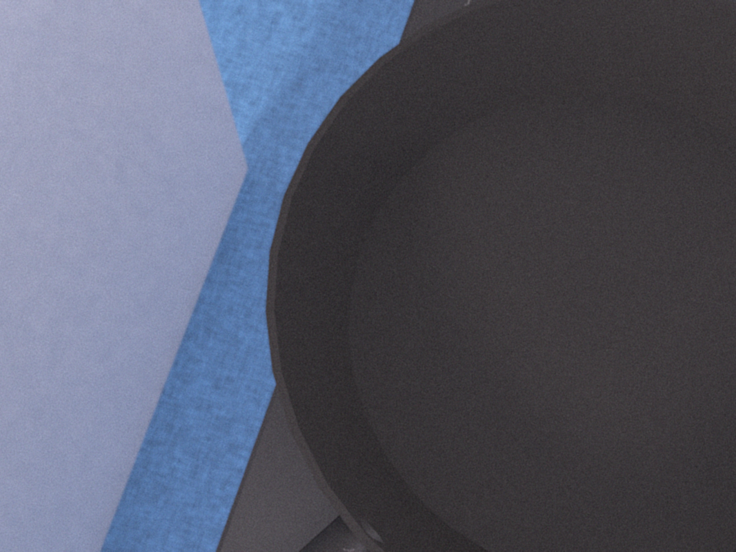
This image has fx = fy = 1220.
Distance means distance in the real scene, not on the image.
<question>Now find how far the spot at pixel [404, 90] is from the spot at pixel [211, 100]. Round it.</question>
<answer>66 cm</answer>
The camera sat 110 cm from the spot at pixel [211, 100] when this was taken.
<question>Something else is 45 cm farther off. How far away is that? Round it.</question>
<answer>155 cm</answer>
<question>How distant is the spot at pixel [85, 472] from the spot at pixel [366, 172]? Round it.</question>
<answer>70 cm</answer>
